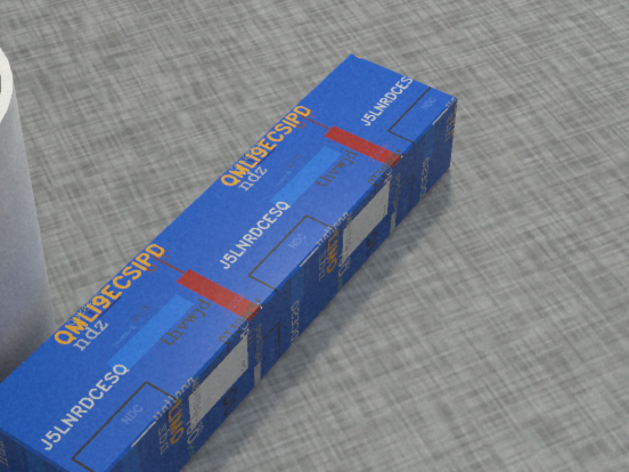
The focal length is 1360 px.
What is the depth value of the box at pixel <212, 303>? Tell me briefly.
Estimated at 0.399 metres.
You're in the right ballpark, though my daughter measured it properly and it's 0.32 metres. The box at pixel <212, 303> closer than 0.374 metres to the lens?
Yep
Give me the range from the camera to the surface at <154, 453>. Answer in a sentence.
It's 0.303 metres away.
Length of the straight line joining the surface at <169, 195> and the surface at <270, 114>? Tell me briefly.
Straight line: 0.045 metres.
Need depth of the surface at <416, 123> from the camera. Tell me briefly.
Depth: 0.366 metres.
